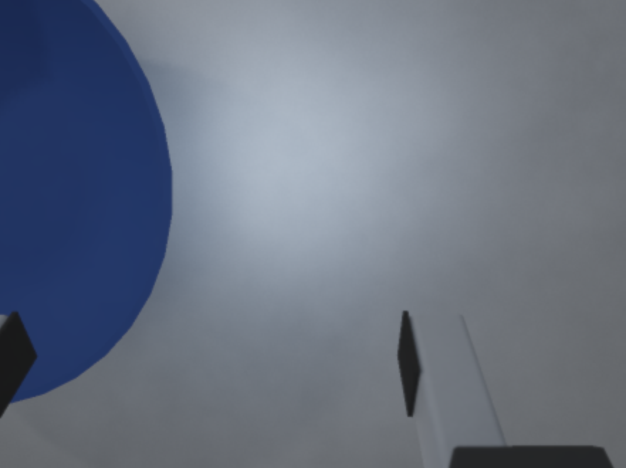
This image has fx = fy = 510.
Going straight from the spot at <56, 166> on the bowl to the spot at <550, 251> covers 19.9 centimeters.
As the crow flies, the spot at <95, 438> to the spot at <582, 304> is 21.6 centimeters.
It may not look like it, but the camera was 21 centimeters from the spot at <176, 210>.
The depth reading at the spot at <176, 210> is 21 centimeters.
